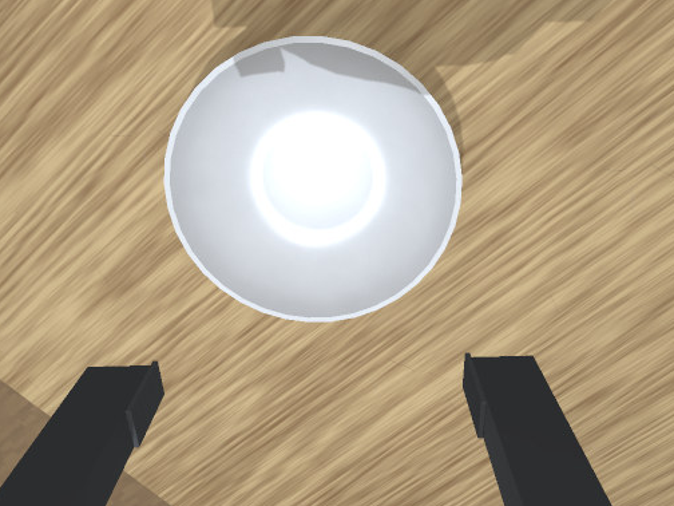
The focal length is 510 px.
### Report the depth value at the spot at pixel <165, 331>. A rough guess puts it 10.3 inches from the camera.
~13.6 inches.

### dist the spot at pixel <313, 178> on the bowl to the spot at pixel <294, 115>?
~1.5 inches.

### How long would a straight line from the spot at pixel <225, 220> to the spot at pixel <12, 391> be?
~54.1 inches.

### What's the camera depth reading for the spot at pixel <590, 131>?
~11.2 inches.

